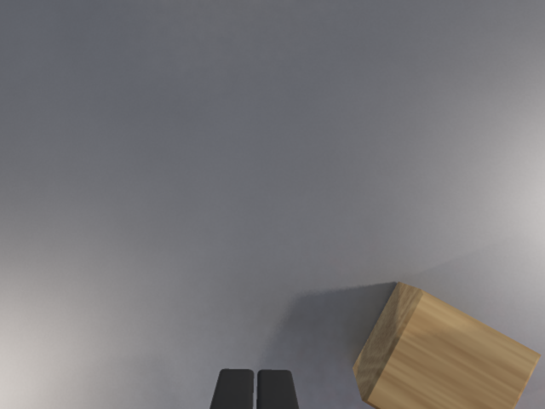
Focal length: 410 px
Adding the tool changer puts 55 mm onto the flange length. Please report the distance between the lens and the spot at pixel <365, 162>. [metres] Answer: Approx. 0.146 m
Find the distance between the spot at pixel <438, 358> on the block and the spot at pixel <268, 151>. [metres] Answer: Approx. 0.087 m
